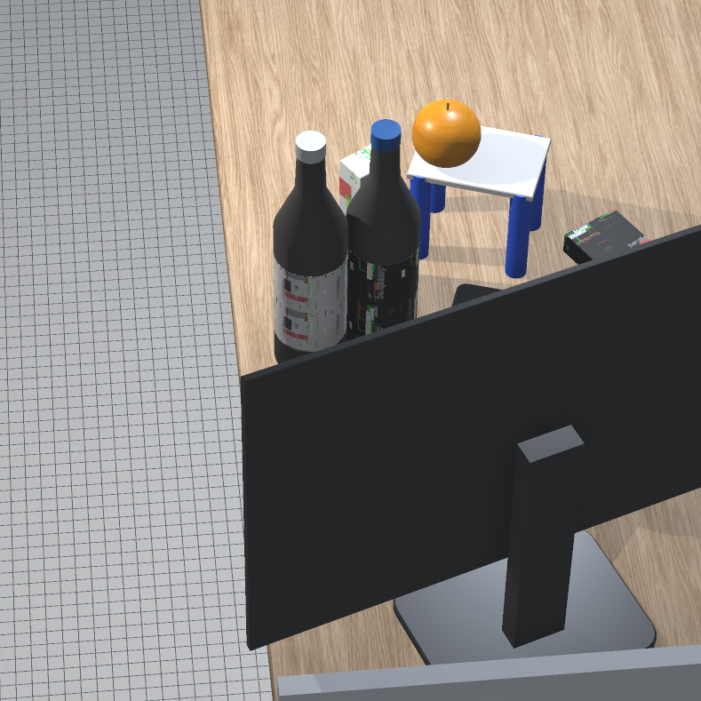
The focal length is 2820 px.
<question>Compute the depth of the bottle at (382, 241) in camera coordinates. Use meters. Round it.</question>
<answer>about 2.8 m</answer>
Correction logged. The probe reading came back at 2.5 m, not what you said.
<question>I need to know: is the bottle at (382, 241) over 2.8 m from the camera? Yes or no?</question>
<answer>no</answer>
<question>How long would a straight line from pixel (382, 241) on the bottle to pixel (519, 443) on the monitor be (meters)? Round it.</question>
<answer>about 0.3 m</answer>
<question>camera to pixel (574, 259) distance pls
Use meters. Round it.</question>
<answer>about 2.7 m</answer>
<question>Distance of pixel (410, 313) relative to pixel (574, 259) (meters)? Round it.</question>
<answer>about 0.2 m</answer>
